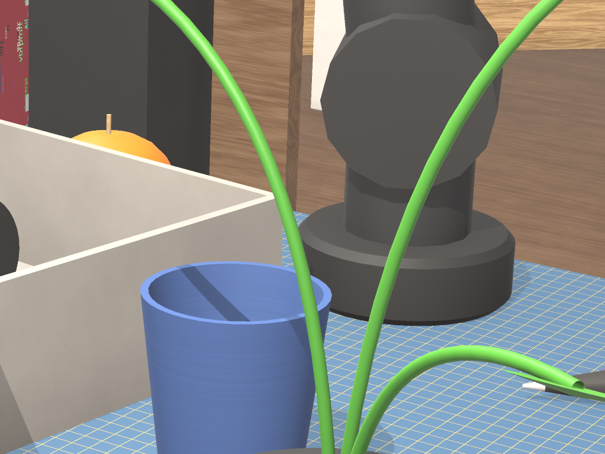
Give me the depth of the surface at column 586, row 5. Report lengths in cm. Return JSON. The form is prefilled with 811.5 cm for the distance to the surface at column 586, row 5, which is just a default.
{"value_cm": 472.8}
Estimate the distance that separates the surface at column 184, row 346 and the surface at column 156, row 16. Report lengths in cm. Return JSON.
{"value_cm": 213.3}
